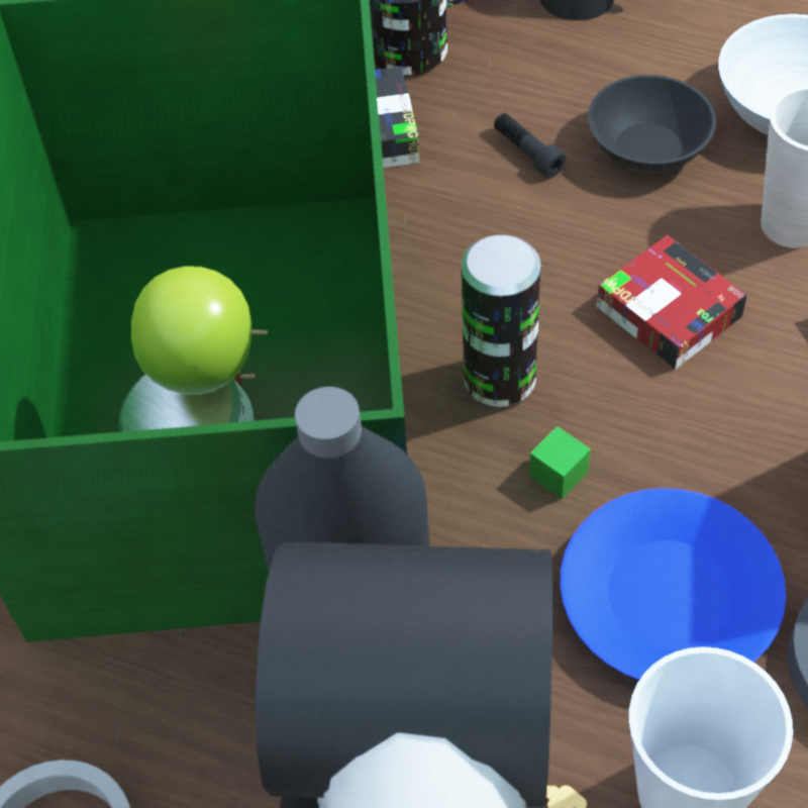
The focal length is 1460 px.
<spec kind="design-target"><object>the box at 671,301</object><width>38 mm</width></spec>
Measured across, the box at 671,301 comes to 87 mm.
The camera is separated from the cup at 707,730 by 890 mm.
